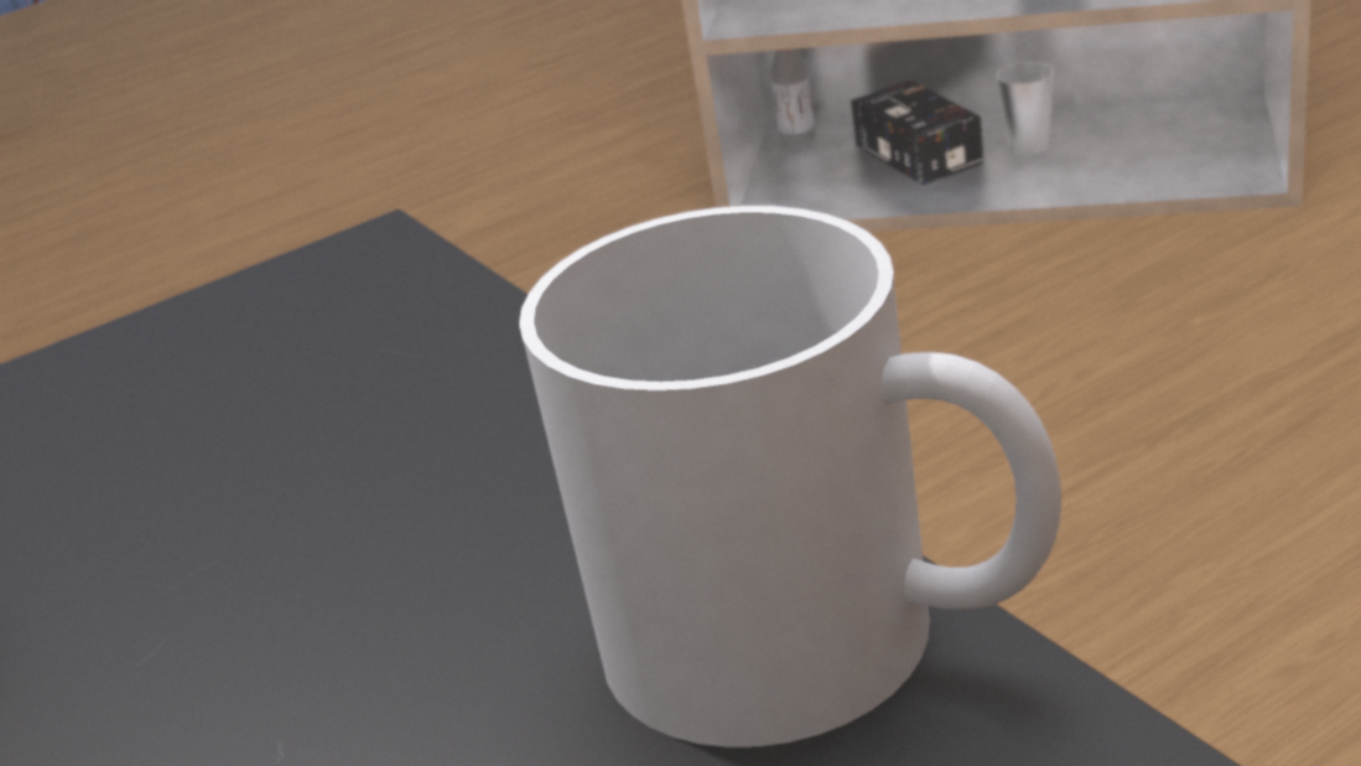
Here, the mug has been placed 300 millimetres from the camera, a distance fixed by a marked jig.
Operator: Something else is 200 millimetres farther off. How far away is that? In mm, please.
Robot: 500 millimetres
